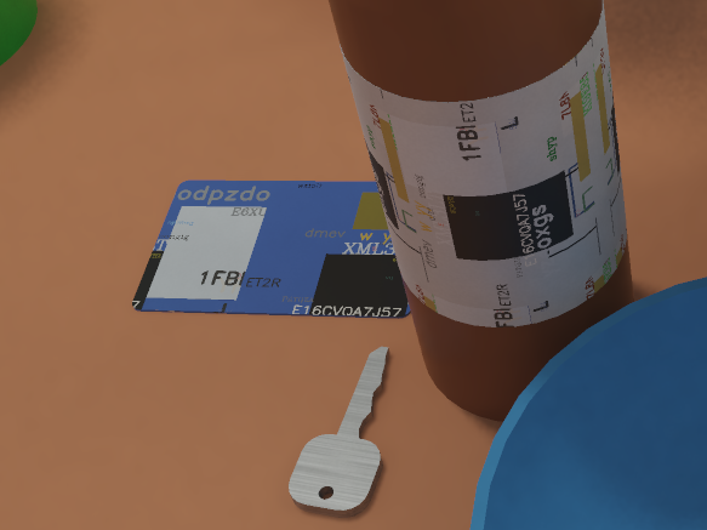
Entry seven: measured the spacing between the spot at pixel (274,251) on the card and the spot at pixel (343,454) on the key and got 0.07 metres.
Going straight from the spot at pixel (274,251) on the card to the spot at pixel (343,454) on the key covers 0.07 metres.
